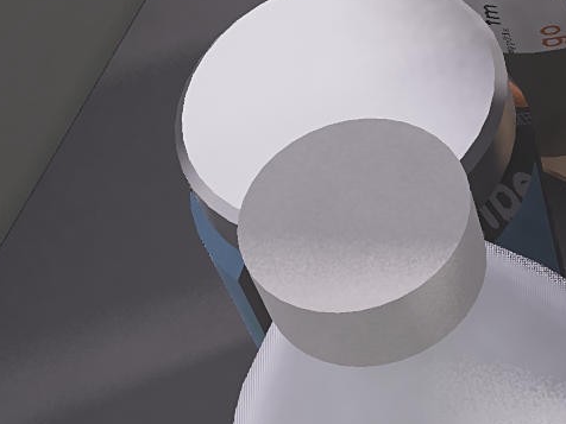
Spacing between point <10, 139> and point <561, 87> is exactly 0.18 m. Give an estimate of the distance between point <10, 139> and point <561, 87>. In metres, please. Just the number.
0.18
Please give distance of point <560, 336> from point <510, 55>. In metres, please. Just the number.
0.124
